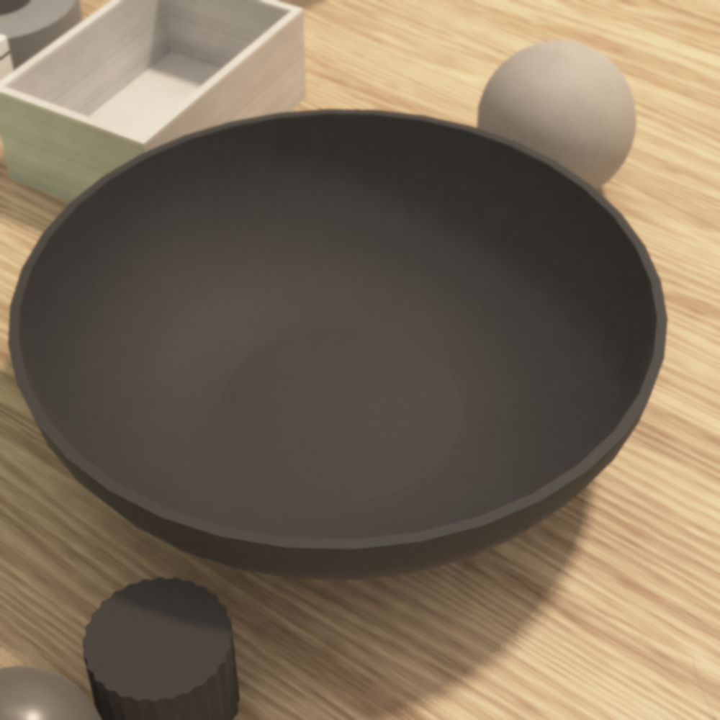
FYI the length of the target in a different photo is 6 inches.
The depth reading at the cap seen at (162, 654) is 13.9 inches.
